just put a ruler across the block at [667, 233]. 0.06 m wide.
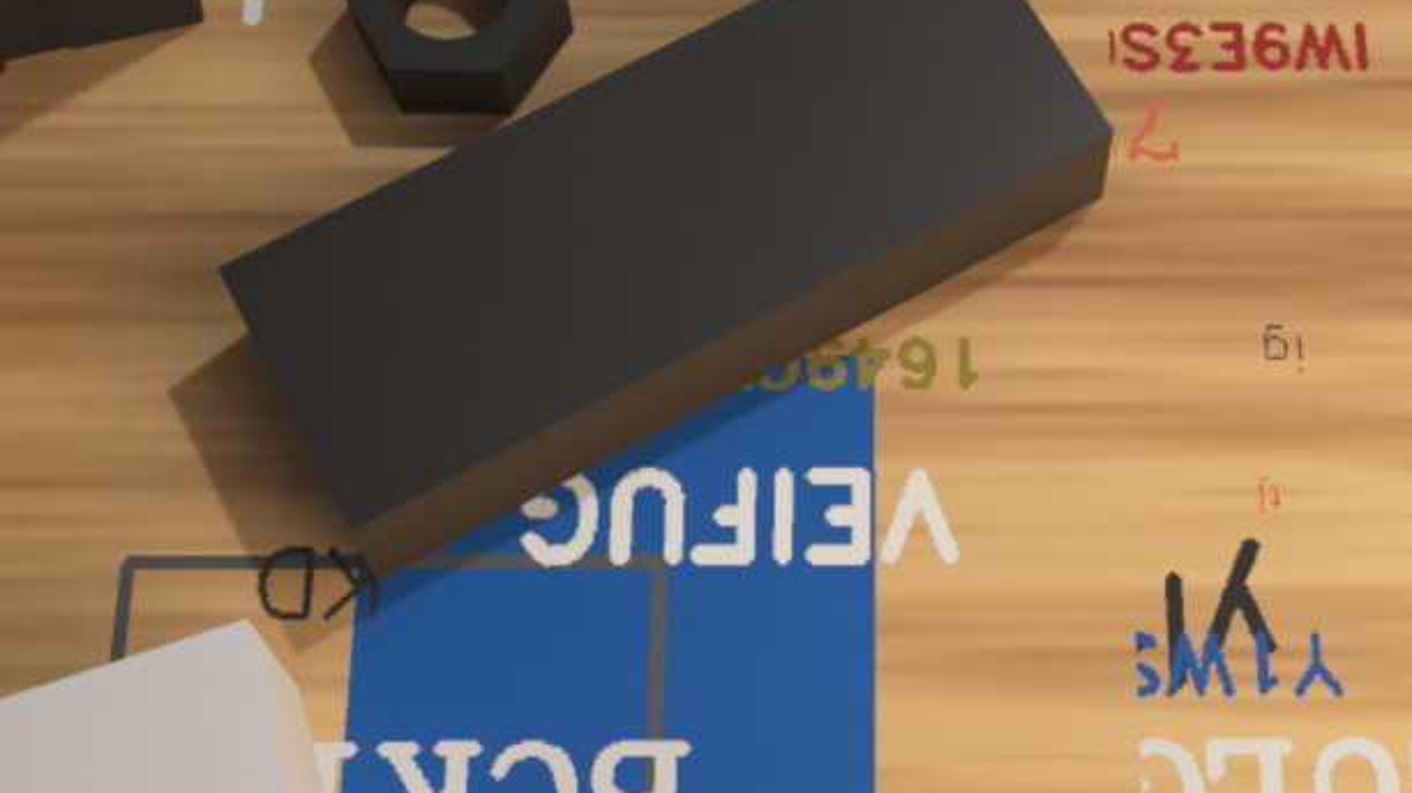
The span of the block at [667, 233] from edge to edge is 0.06 m.
